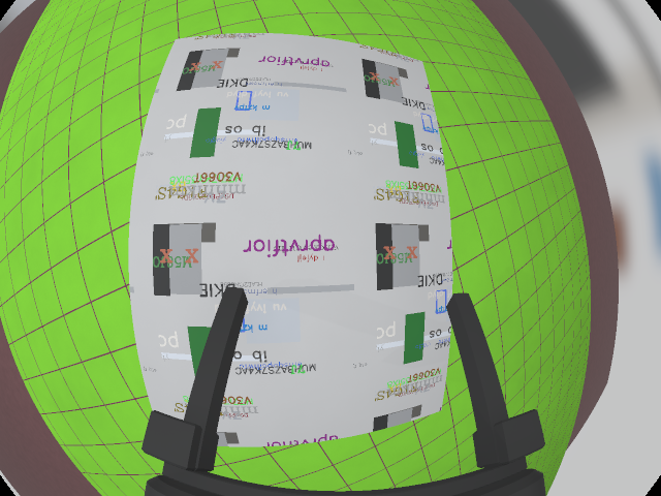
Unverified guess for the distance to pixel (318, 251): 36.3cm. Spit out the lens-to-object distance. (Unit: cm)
14cm.
